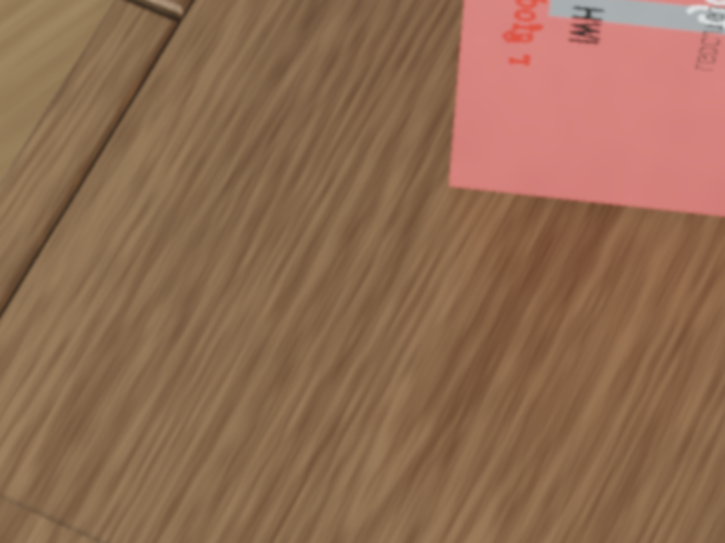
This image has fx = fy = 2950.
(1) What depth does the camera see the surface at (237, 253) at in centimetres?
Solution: 57.1 cm.
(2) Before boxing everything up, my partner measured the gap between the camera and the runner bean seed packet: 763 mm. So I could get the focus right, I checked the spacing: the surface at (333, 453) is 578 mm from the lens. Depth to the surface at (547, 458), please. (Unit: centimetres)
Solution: 57.8 cm.
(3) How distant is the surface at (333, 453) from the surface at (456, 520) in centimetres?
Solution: 2.8 cm.
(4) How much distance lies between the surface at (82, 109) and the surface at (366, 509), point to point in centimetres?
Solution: 10.8 cm.
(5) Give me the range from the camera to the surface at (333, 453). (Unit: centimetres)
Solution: 57.8 cm.
